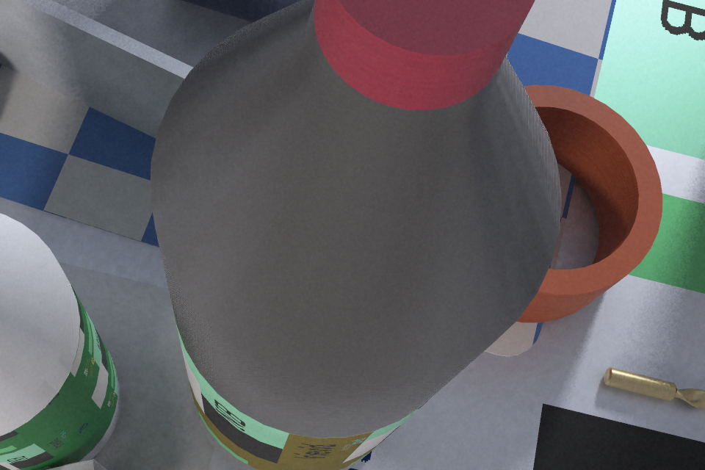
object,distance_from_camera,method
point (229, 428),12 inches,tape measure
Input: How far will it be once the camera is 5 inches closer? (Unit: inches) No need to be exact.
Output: 7 inches
